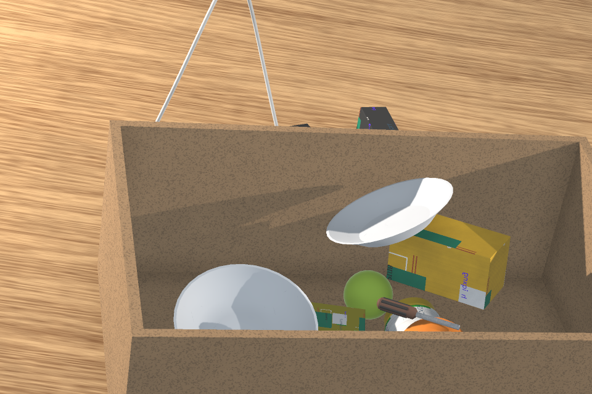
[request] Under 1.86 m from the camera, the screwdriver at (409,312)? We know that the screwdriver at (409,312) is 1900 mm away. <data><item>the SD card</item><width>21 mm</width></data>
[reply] no
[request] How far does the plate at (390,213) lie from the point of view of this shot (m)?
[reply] 2.08
